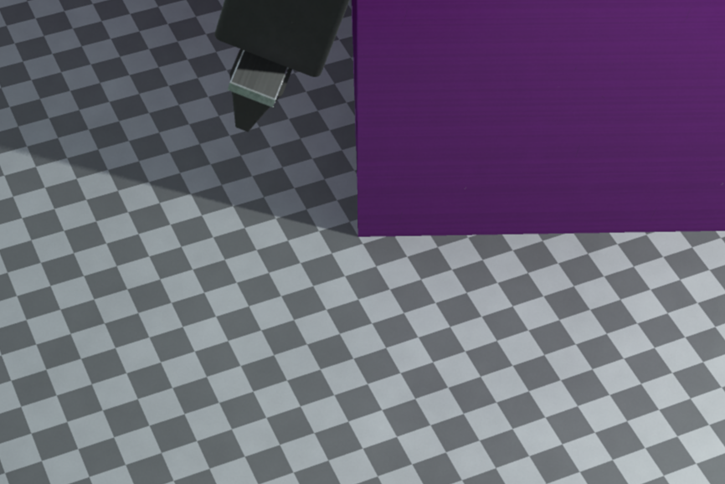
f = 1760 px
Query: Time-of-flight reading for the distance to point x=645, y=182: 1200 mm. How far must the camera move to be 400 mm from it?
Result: That comes to 800 mm.
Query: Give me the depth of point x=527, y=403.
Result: 1129 mm.
